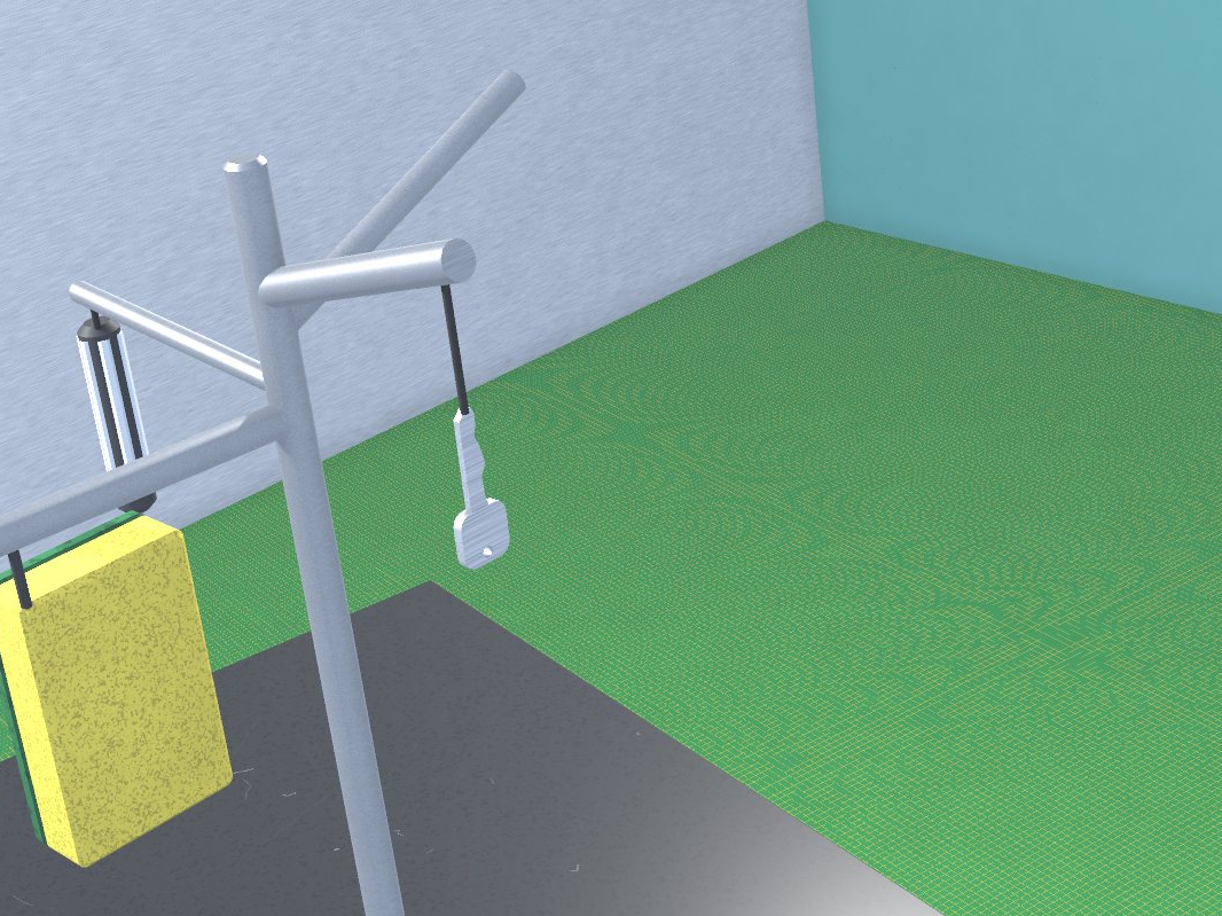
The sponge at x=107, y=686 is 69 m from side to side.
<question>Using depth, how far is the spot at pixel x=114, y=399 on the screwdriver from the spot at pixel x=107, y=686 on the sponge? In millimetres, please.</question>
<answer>149 millimeters.</answer>
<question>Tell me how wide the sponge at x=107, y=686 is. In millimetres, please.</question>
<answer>That 69 m doesn't fit this picture. I'd estimate 69 millimeters.</answer>
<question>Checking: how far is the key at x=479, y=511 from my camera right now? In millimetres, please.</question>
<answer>775 millimeters.</answer>
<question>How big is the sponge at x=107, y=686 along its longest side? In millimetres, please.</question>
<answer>103 millimeters.</answer>
